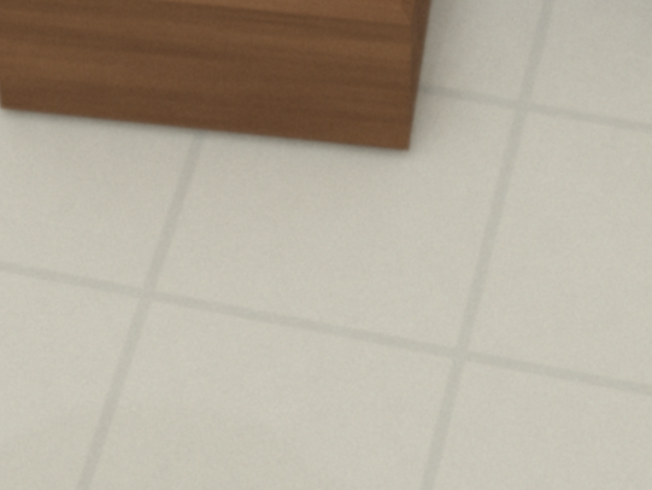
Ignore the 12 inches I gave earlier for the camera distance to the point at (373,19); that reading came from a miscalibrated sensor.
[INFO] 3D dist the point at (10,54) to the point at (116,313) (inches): 1.3
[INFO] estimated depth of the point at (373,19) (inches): 13
